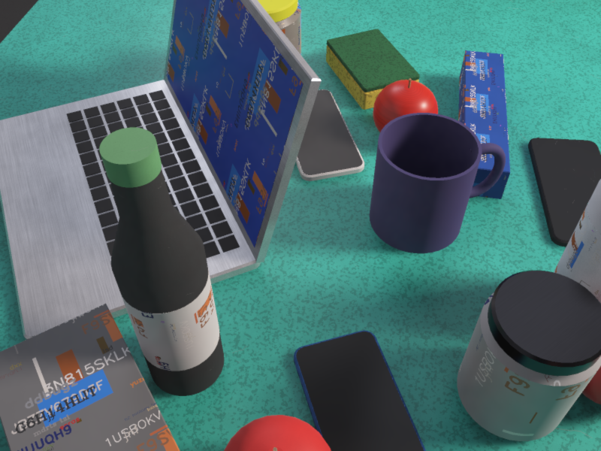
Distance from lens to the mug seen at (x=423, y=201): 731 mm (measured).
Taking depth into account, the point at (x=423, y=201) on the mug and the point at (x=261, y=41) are 261 mm apart.
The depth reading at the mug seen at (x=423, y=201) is 731 mm.
